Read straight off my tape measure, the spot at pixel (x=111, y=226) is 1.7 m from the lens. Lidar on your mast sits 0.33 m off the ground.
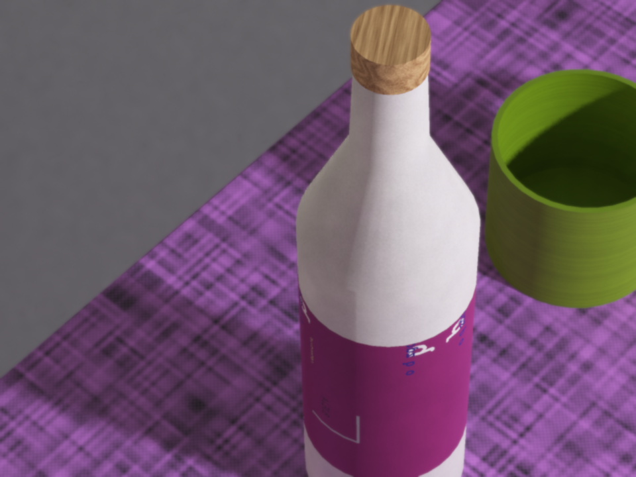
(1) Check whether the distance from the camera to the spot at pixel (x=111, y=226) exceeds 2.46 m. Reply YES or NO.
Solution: NO
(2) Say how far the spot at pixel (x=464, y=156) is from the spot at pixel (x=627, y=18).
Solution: I get 0.102 m.
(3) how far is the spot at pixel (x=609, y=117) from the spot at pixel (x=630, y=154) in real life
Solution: 0.019 m
